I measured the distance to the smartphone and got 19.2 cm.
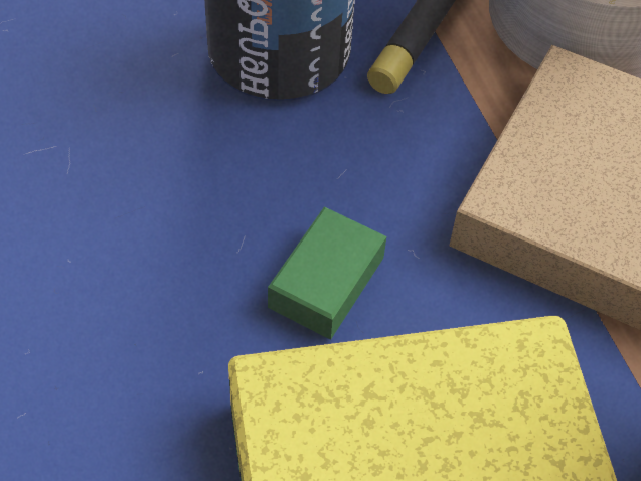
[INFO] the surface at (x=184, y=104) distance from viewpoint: 41.8 cm
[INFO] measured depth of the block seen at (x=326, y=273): 36.2 cm
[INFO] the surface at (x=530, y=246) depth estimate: 36.5 cm
